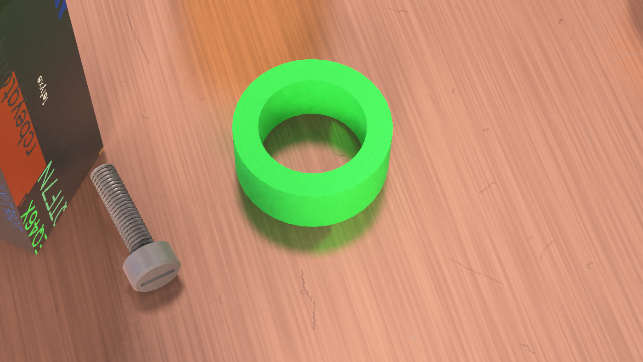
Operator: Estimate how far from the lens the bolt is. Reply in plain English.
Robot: Roughly 36.2 centimetres from the viewpoint.
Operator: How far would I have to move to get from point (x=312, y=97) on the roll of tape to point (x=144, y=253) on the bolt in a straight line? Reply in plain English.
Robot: About 7.3 centimetres, straight-line.
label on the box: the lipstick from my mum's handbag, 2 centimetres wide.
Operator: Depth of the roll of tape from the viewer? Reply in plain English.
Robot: Depth: 39.4 centimetres.
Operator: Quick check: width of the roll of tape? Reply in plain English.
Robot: Approximately 4.6 centimetres.
